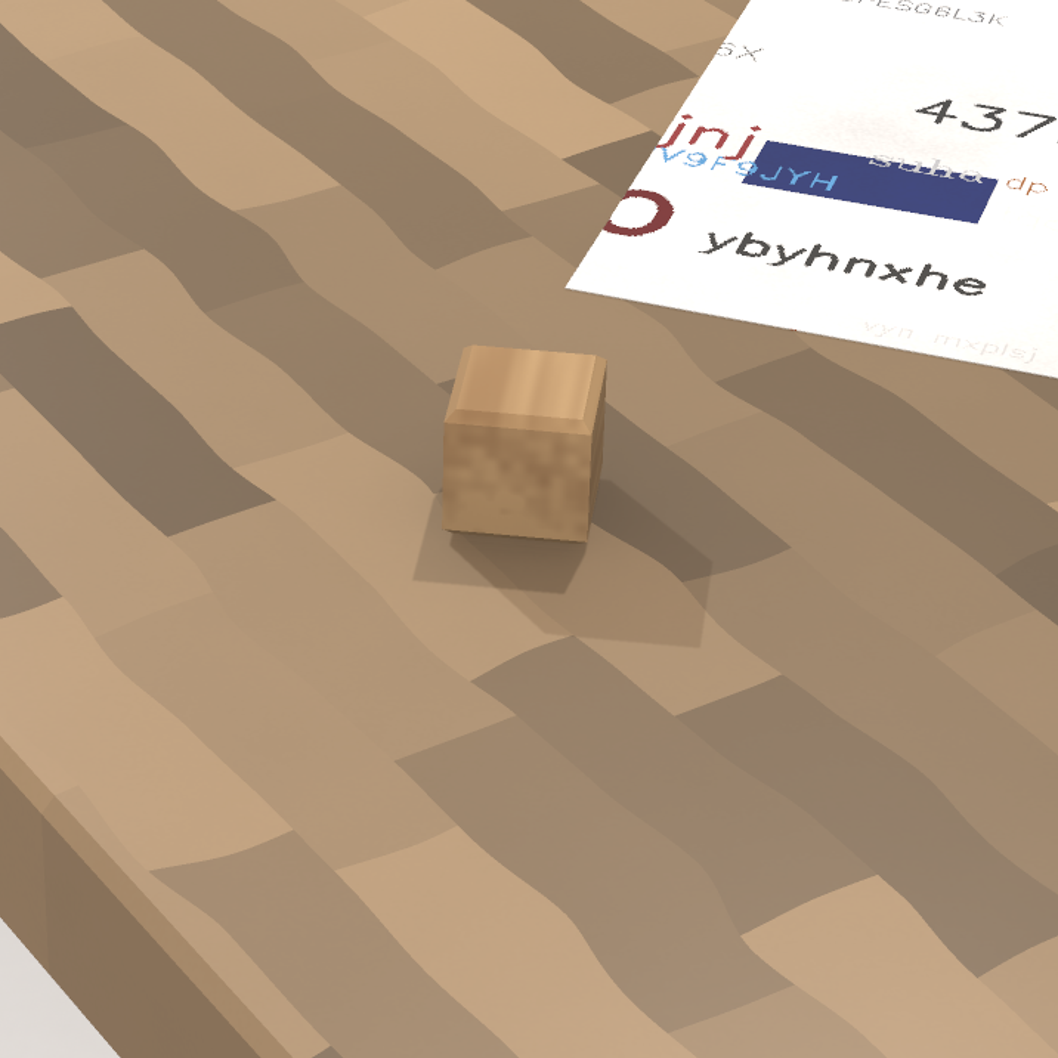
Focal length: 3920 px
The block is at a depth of 52.6 cm.
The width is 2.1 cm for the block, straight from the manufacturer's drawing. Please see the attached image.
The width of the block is 2.1 cm.
